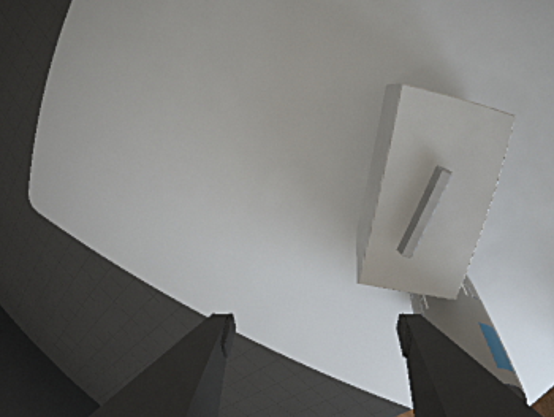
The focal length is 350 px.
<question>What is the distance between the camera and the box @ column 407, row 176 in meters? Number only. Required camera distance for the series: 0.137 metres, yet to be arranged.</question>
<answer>0.163</answer>
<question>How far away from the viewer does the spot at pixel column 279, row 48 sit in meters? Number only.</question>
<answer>0.221</answer>
